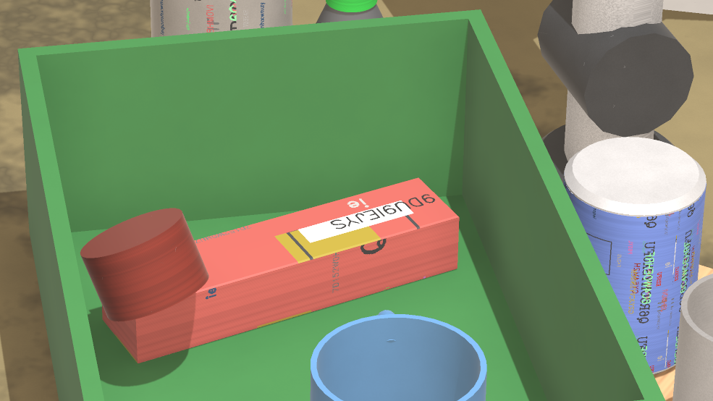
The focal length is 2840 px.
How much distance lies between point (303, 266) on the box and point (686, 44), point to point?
0.39 m
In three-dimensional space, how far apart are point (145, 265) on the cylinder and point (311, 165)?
0.2 m
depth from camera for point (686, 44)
1.81 m
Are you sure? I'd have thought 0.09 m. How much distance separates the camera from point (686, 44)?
1.81 m
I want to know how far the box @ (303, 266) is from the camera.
1.53 m
